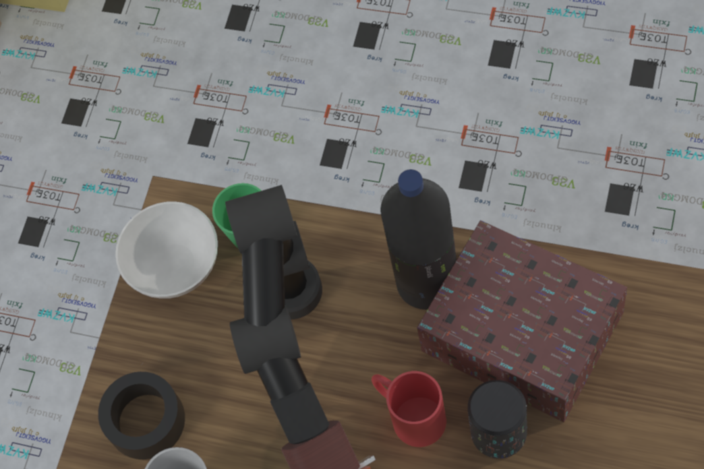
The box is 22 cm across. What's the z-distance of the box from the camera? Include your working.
Actual span ≈ 22.0 cm (as stated)
Edges: (445, 279), (599, 356)
Span in pixels = √((599 - 445)² + (356 - 279)²) = 172 px
Focal length ≈ 1450 px
Depth = focal length · actual span / span in pixels = 1450 · 22.0 / 172 = 185.5 cm
